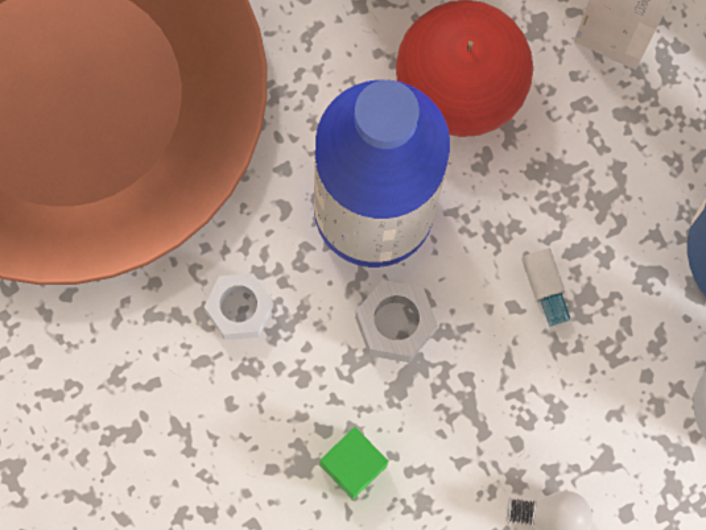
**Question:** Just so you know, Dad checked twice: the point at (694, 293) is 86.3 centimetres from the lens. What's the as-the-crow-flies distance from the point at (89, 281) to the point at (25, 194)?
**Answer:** 5 centimetres

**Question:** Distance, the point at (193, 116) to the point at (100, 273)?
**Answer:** 7.7 centimetres

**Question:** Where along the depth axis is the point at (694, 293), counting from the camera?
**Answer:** 86.3 centimetres

